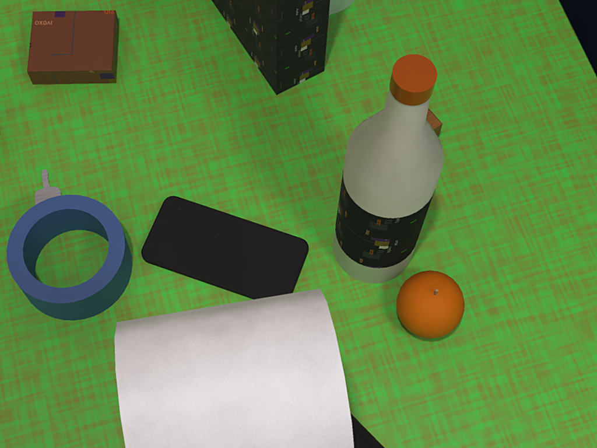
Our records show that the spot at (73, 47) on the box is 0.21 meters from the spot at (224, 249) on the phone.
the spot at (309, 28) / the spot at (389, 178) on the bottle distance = 0.197 meters.
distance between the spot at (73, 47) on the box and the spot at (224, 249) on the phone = 0.21 meters.
